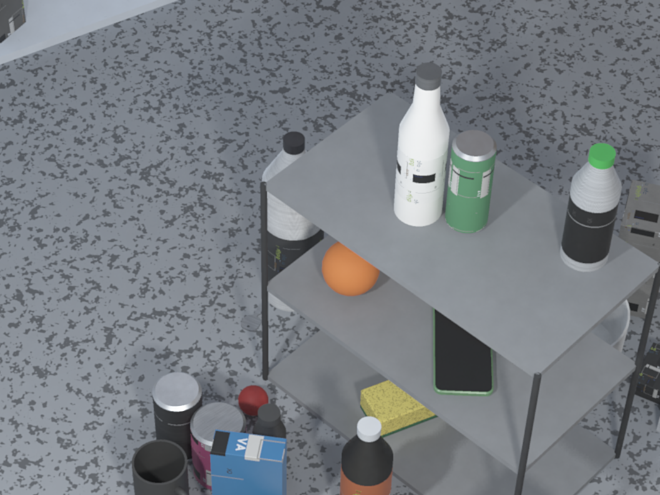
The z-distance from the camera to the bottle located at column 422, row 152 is 2.21 m.
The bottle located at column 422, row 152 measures 0.06 m across.
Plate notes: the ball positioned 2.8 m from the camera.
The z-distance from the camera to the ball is 2.8 m.
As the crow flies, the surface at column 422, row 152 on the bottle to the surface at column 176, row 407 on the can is 0.56 m.
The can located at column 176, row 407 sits 2.68 m from the camera.
